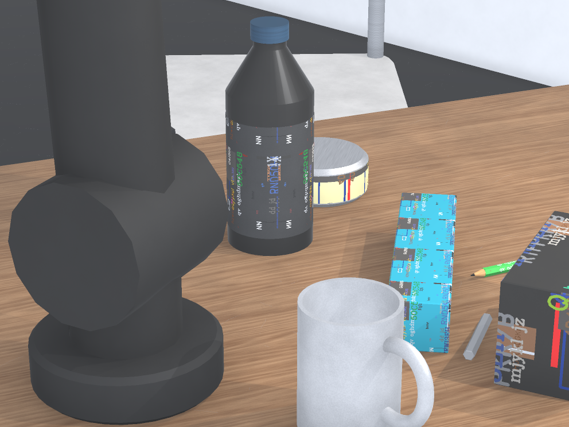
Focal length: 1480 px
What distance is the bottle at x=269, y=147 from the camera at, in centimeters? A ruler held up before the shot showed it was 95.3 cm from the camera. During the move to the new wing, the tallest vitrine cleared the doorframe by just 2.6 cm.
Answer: 95.3
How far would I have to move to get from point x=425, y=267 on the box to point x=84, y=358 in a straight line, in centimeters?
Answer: 22
